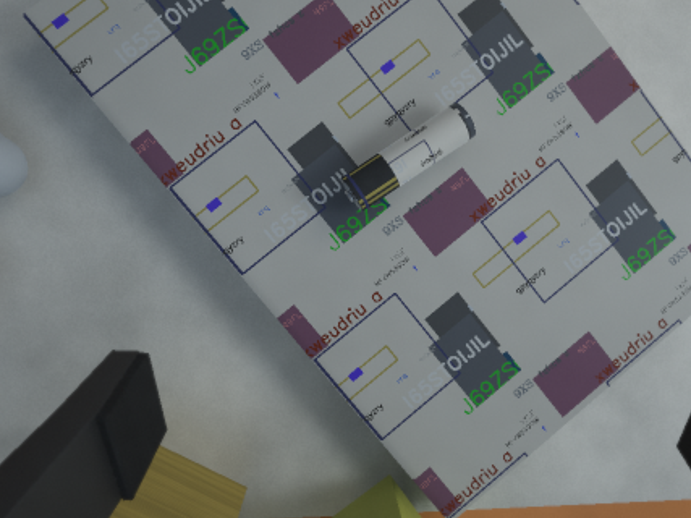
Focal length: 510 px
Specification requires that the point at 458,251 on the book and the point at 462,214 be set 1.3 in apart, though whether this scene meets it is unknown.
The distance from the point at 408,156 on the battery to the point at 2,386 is 7 in.
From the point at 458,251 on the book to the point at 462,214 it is 0.6 in.
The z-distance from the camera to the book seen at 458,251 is 7.6 in.
